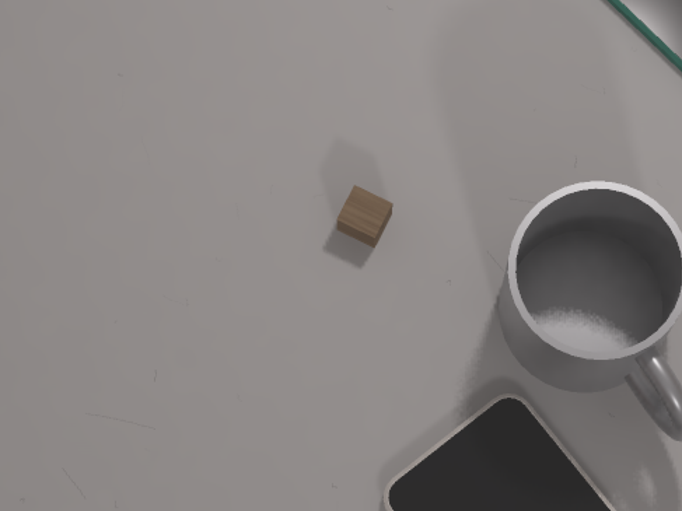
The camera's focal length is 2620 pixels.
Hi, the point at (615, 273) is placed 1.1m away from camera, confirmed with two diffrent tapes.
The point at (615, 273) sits 1.1m from the camera.
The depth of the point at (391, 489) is 1.08m.
